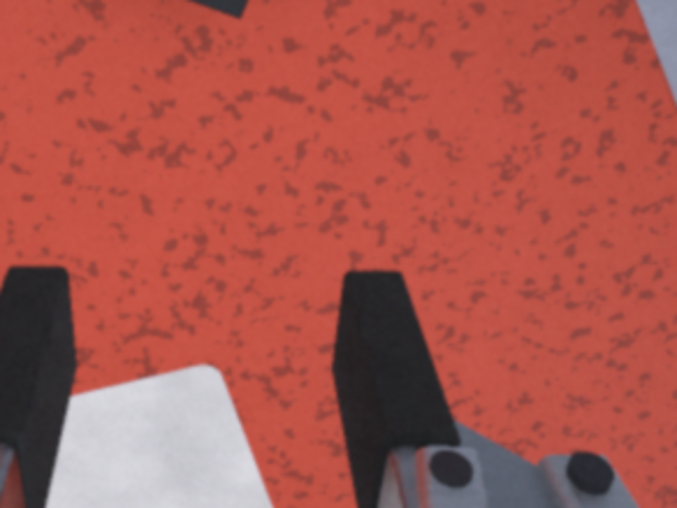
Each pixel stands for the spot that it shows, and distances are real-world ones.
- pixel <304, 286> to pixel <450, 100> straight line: 9.3 cm
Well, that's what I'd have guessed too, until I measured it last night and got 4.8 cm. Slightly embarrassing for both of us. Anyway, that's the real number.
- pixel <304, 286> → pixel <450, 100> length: 4.8 cm
